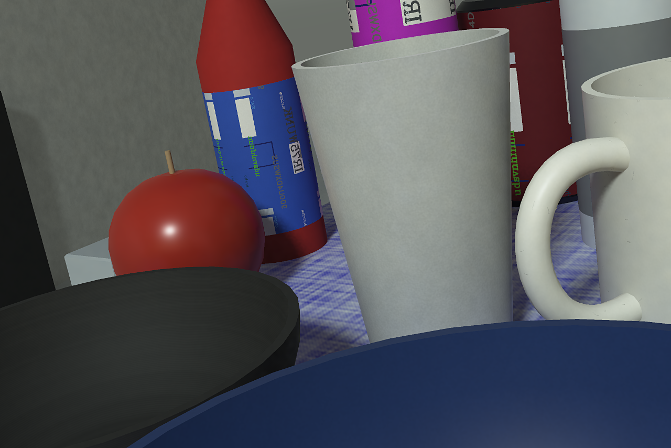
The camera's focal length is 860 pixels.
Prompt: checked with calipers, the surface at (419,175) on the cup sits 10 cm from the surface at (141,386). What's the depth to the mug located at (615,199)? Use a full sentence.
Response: The camera is separated from the mug located at (615,199) by 21.2 cm.

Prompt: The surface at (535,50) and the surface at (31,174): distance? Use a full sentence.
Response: From the surface at (535,50) to the surface at (31,174) it is 281.7 cm.

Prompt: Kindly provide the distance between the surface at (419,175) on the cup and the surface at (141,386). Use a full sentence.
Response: The segment joining the surface at (419,175) on the cup and the surface at (141,386) has a length of 10 cm.

